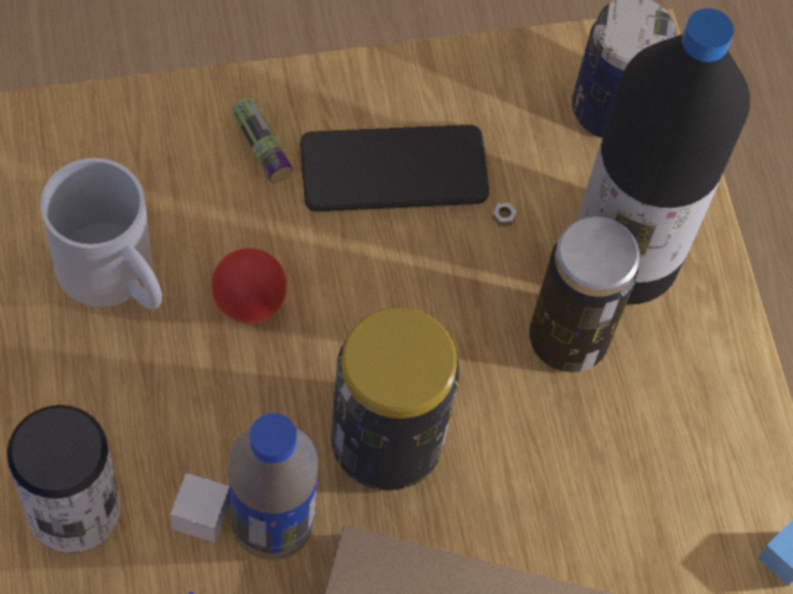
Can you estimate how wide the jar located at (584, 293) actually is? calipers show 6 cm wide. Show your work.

Physical span ≈ 6.0 cm (as stated)
There's nothing to calculate: the width is 6.0 cm.
